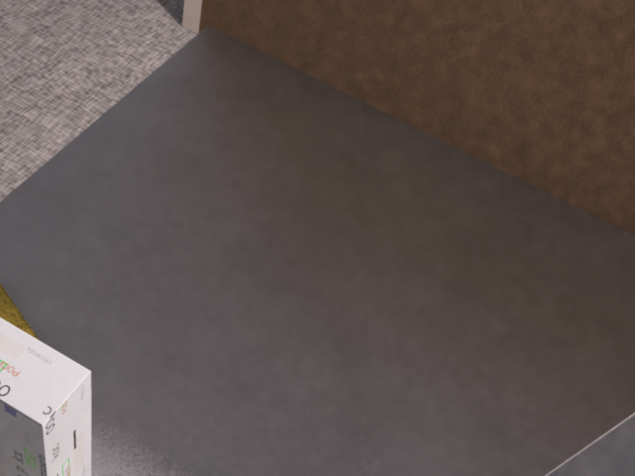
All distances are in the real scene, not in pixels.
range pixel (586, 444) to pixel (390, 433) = 162 mm
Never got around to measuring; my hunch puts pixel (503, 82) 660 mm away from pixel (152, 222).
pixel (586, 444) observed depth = 692 mm
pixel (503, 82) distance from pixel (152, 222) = 357 mm
